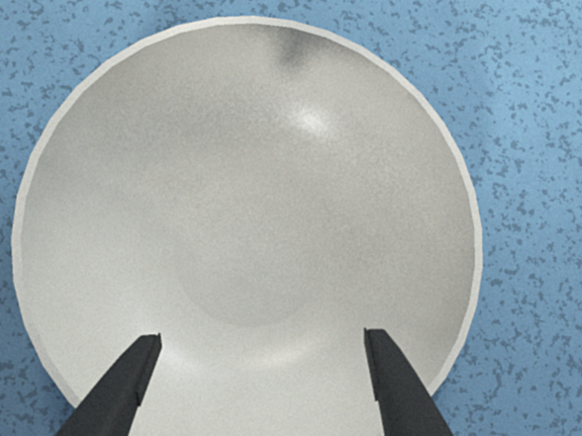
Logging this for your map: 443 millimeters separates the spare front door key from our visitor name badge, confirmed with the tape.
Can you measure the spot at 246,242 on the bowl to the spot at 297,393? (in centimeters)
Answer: Roughly 6.8 cm.
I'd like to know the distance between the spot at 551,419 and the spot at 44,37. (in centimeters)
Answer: Roughly 29.3 cm.
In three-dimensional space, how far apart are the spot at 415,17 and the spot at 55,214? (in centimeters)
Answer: Roughly 19.7 cm.
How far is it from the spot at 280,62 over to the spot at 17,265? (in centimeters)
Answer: Roughly 12.9 cm.
